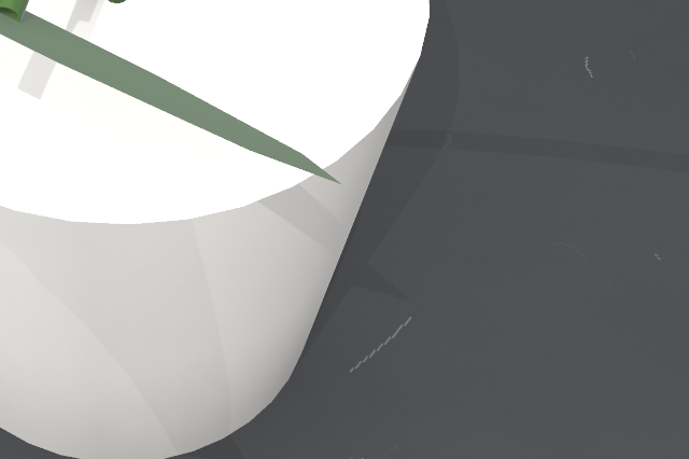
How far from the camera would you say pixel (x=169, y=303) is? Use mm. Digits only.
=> 432
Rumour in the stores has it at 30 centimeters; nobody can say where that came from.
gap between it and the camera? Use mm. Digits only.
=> 432
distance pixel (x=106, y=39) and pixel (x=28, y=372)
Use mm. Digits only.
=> 64
